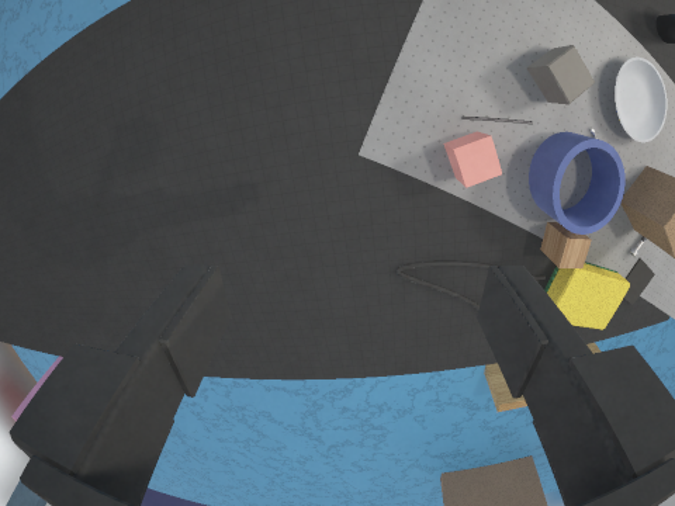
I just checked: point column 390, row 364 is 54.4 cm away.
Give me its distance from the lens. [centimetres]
54.4 cm

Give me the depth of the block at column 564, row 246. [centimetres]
35.3 cm

